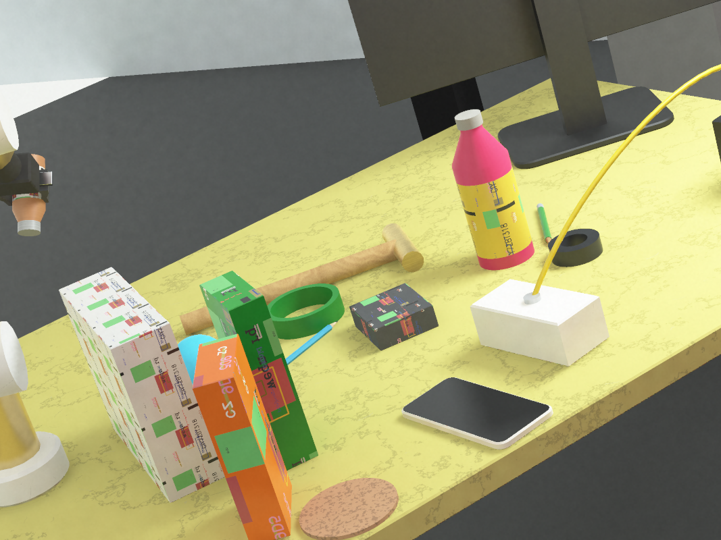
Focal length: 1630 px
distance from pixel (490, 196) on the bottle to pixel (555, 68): 0.38m
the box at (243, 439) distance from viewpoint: 1.44m
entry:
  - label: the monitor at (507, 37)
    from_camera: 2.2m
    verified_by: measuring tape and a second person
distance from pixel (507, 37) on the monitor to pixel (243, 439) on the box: 0.92m
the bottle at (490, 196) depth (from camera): 1.88m
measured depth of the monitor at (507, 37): 2.2m
